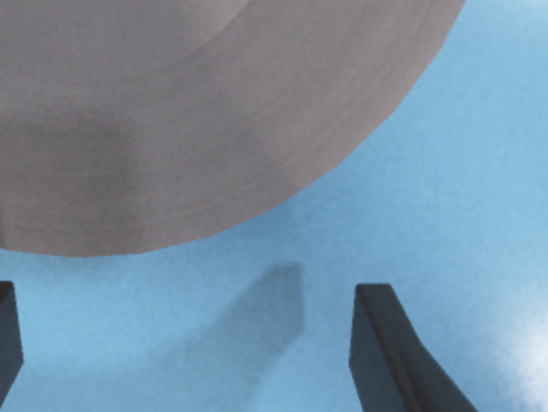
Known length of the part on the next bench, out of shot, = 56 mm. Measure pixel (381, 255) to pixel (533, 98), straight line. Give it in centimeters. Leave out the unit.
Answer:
5
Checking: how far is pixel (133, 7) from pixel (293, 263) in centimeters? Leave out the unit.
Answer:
7.3
